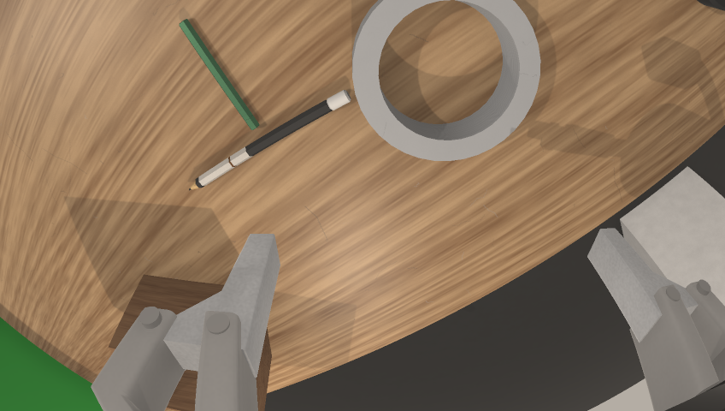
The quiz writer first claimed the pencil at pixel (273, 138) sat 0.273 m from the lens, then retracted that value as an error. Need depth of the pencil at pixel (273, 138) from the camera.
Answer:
0.203 m
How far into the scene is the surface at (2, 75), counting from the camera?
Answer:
0.16 m
